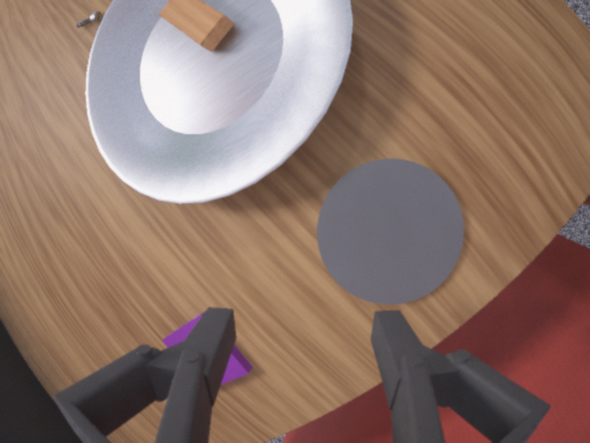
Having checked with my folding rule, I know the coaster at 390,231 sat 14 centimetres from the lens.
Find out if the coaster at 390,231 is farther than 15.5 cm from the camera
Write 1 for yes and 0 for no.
0

